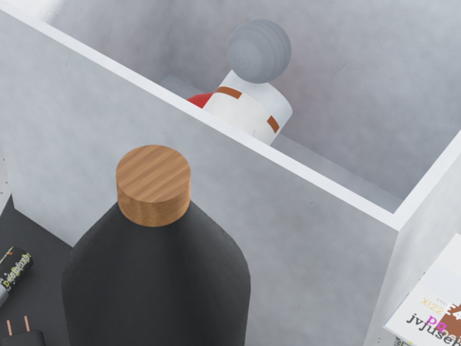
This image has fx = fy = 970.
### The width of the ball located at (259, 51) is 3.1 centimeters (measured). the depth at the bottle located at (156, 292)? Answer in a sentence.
The bottle located at (156, 292) has a depth from the camera of 30.2 centimeters.

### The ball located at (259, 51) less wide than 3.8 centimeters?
yes

